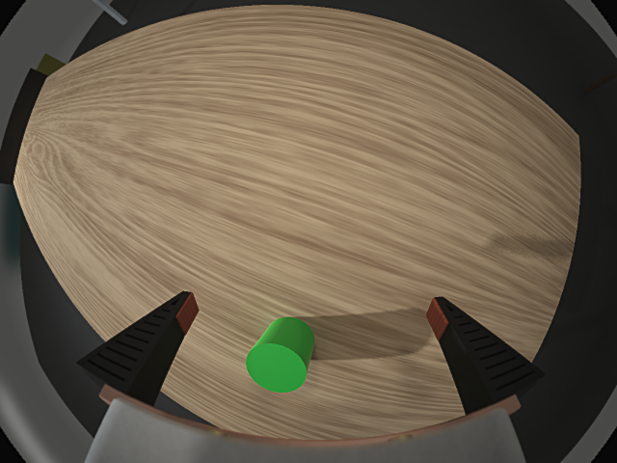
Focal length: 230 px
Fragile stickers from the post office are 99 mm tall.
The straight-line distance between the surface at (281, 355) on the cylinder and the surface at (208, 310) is 97 mm.
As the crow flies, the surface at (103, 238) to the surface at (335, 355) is 314 mm.
